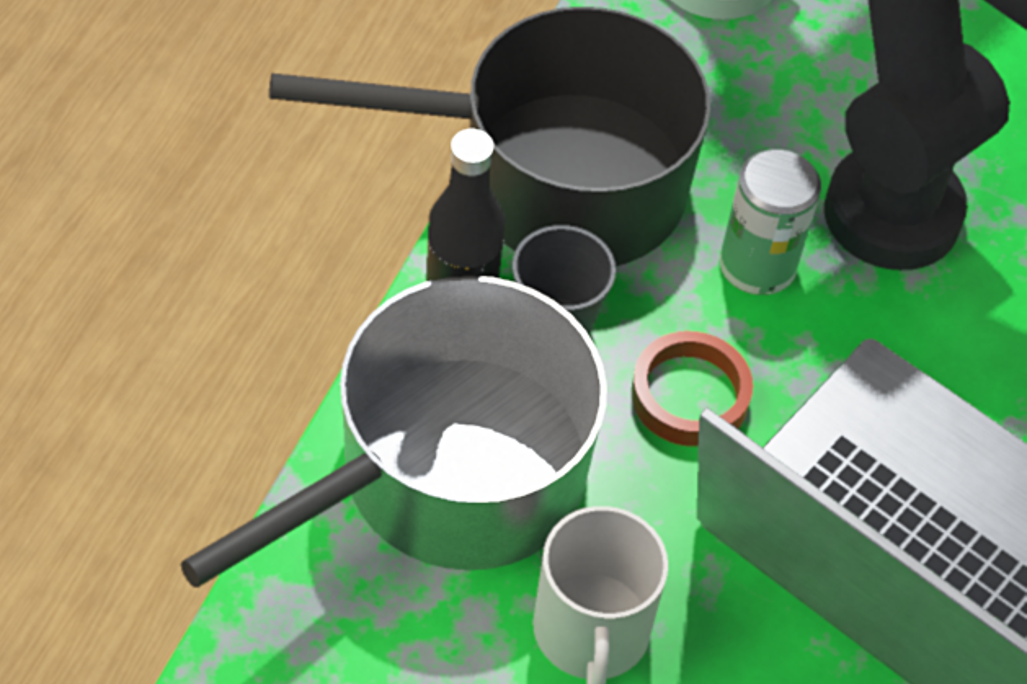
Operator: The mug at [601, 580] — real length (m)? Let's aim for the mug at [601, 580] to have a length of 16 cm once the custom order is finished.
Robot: It's 0.13 m long.
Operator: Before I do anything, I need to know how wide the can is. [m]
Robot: Approximately 0.06 m.
